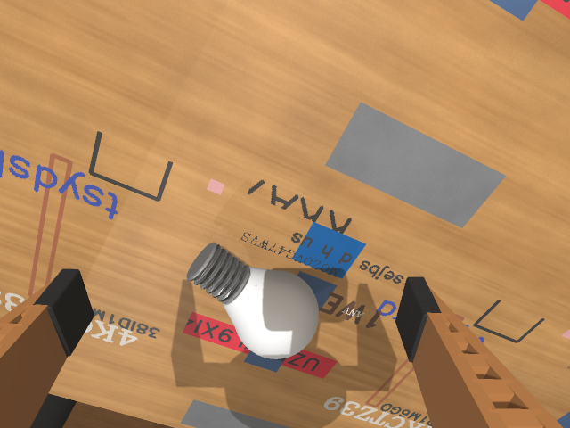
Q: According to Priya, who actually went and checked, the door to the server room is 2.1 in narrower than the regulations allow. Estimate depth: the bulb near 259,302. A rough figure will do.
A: Approximately 8 in.
